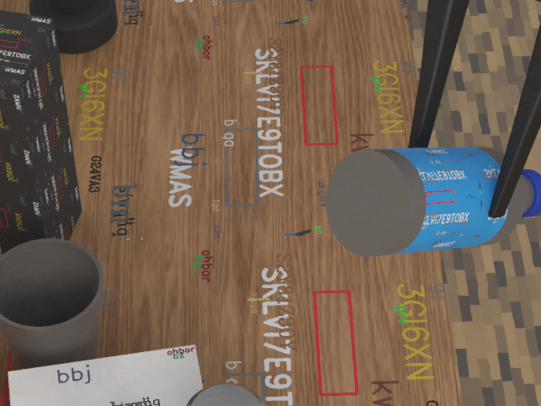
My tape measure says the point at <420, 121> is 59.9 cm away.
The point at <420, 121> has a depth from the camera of 59.9 cm.
